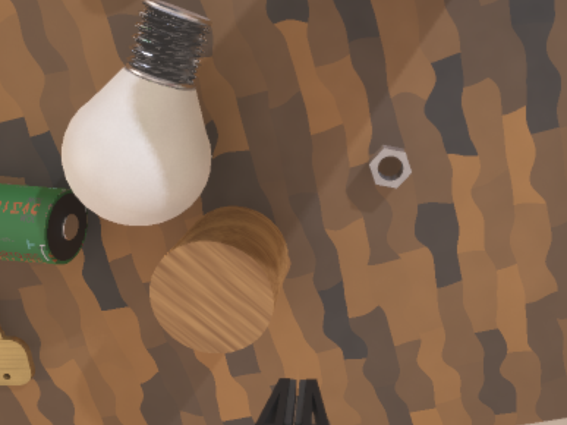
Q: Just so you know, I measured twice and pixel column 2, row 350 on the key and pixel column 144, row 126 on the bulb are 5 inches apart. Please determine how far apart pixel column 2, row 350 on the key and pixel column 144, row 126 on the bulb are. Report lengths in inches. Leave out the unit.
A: 5
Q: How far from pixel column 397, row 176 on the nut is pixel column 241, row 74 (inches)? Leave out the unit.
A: 2.4
